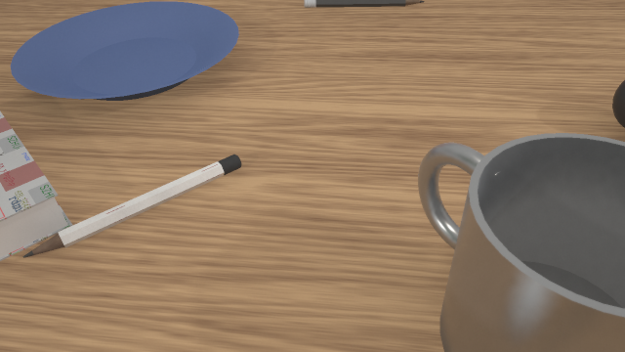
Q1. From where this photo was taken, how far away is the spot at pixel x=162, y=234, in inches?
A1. 10.8 in

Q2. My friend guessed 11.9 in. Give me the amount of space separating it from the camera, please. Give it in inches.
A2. 10.8 in

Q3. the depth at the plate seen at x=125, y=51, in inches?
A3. 17.6 in

